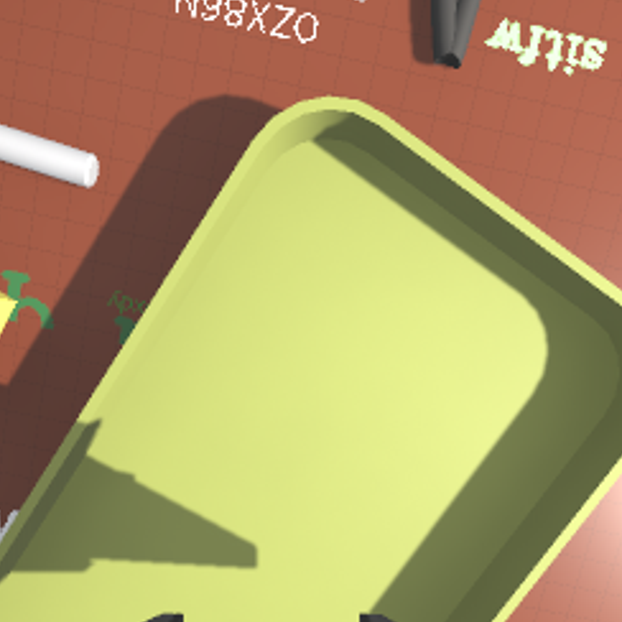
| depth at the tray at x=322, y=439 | 168mm |
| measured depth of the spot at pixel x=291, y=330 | 169mm |
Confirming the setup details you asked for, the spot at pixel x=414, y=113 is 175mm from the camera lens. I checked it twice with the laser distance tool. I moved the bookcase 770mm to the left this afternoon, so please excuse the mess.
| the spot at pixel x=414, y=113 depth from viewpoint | 175mm |
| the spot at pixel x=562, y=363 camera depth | 170mm |
